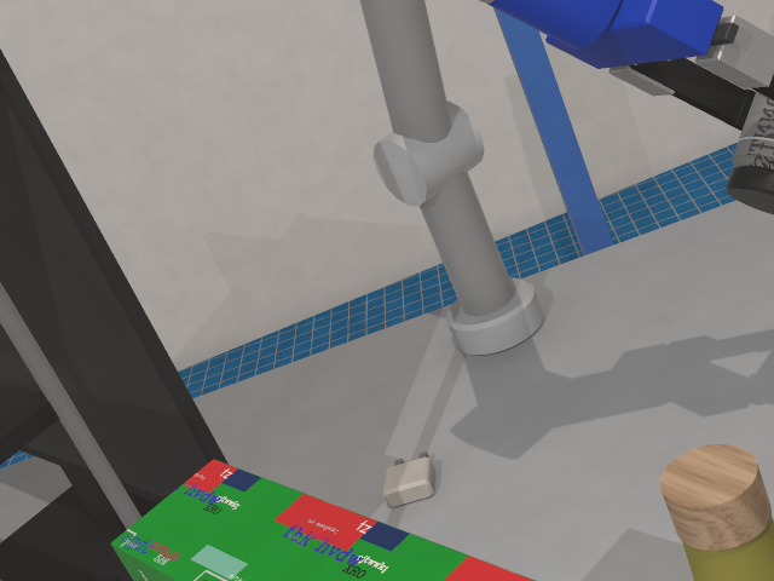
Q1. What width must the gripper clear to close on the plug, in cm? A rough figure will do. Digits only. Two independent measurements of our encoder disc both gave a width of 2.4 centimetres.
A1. 4

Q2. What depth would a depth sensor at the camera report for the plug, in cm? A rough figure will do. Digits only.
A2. 95

